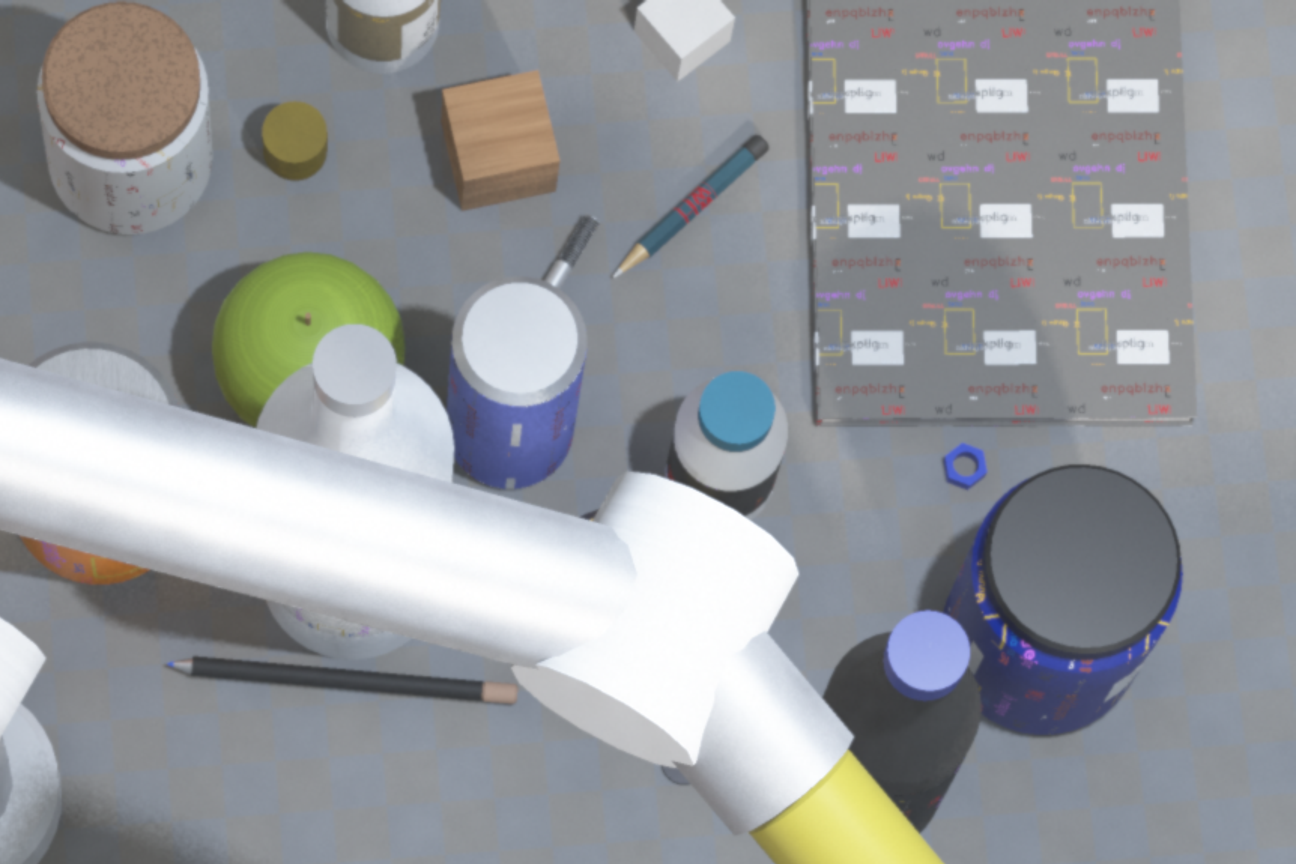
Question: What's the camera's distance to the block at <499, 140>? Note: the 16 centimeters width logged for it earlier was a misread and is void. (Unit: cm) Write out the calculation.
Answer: Actual span ≈ 4.4 cm
Endpoints: (448, 151), (553, 129)
Span in the image = sqrt((553 - 448)^2 + (151 - 129)^2) = 107 px
Focal length ≈ 5390 px
Depth = focal length * actual span / span in the image = 5390 * 4.4 / 107 = 221.6 cm
